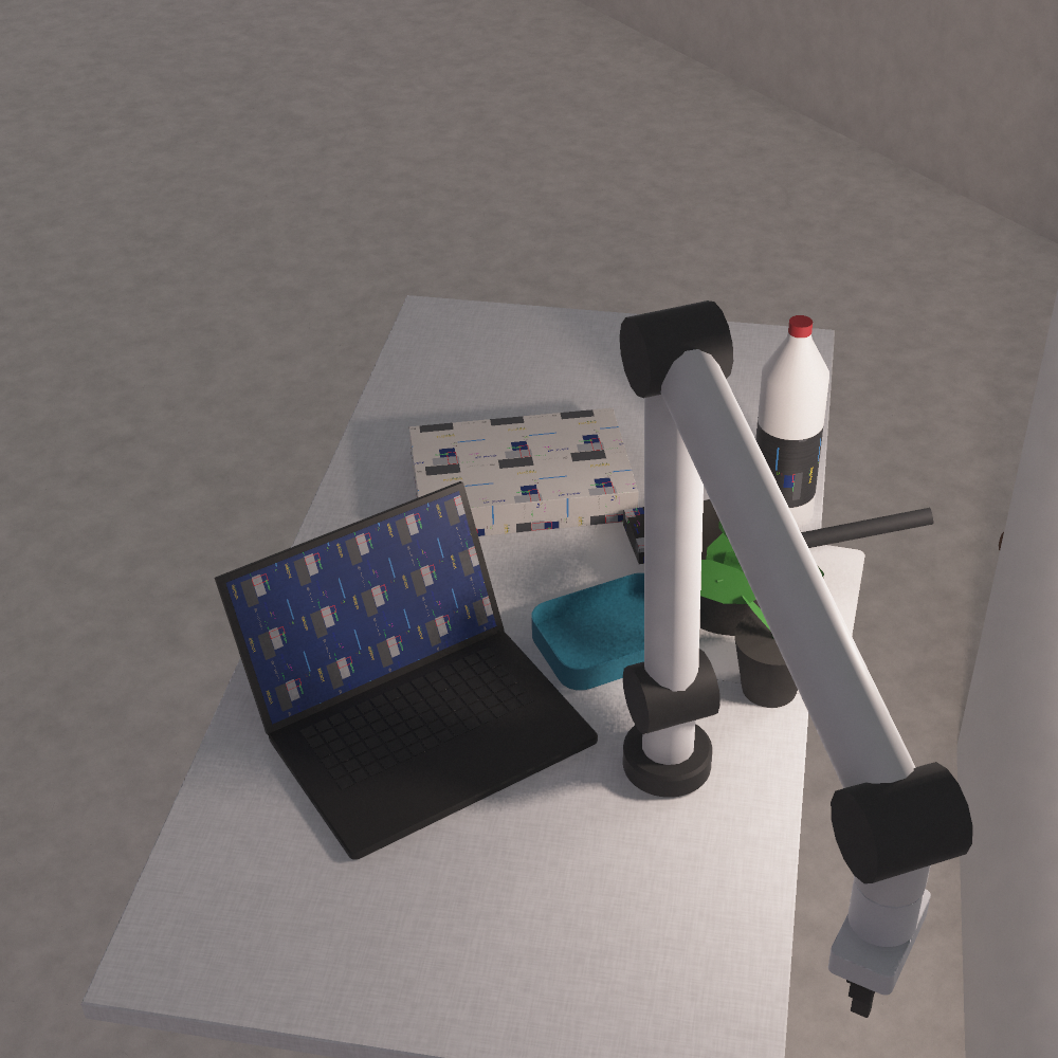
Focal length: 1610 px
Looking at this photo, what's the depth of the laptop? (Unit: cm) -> 199
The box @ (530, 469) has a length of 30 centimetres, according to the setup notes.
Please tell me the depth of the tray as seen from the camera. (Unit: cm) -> 206
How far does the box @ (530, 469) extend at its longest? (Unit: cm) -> 30
